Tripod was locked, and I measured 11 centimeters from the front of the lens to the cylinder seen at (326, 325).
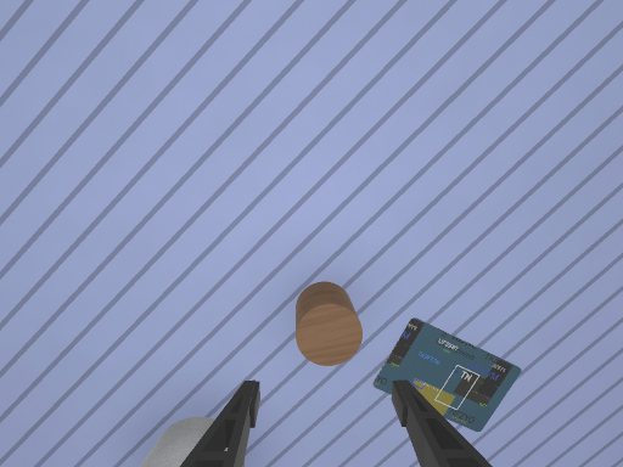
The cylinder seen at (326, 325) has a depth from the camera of 11 centimeters.
